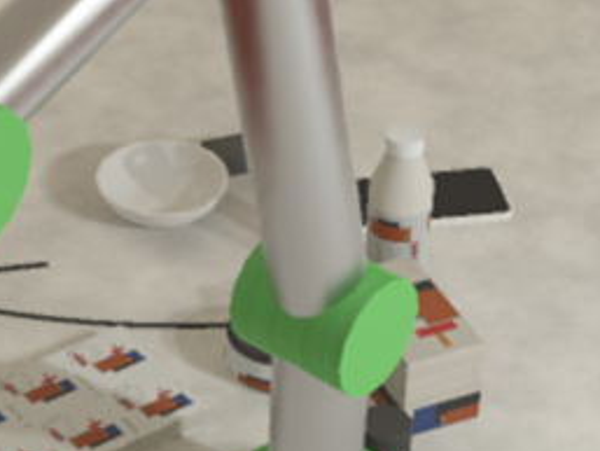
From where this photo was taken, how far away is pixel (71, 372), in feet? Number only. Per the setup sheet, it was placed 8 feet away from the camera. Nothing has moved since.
8
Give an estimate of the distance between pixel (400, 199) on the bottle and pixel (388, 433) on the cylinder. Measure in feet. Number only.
0.8
